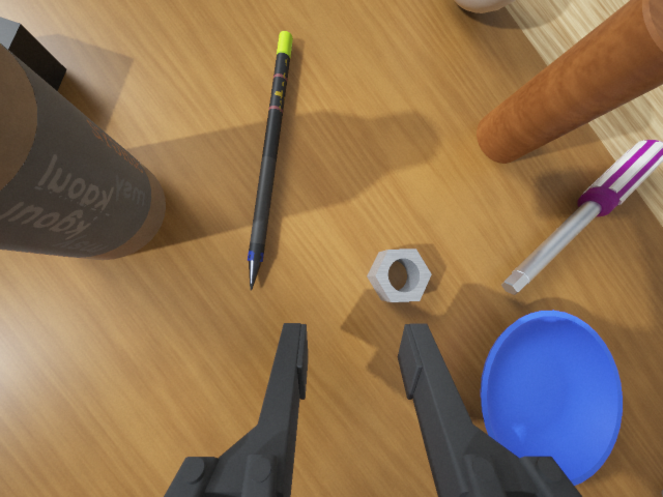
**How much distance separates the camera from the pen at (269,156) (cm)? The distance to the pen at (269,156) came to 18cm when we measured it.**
18

